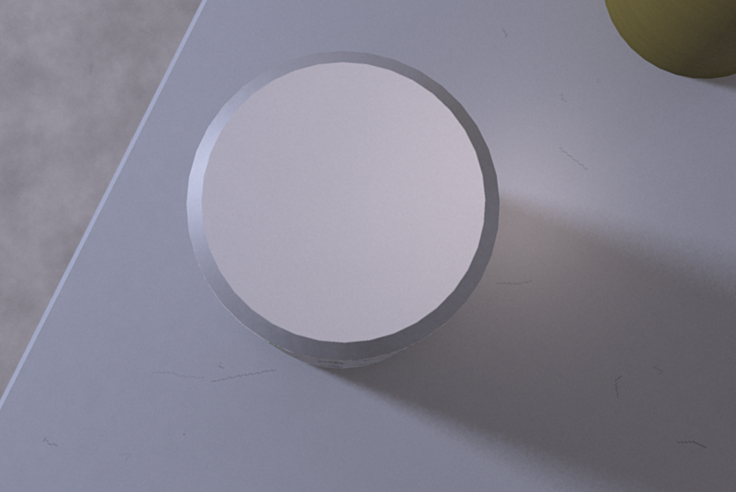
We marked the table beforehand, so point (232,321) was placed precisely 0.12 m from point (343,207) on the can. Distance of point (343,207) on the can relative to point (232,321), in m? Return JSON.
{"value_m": 0.12}

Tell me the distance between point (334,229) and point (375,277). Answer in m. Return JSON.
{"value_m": 0.015}

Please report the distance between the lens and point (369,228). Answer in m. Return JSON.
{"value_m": 0.255}

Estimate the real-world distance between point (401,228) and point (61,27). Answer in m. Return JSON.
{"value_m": 1.138}

